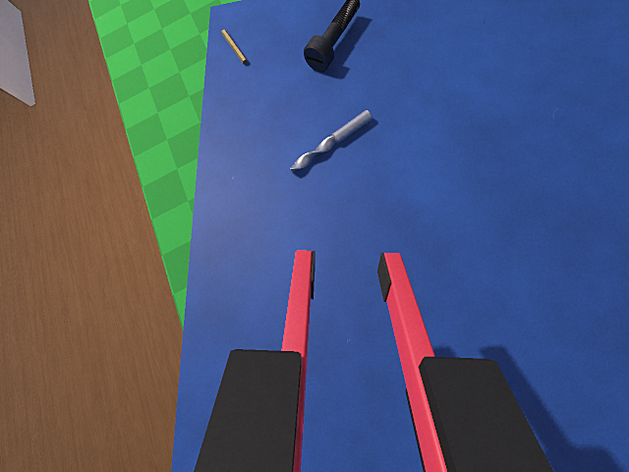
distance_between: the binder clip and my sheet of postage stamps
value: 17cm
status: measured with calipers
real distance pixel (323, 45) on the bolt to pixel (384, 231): 14.9cm
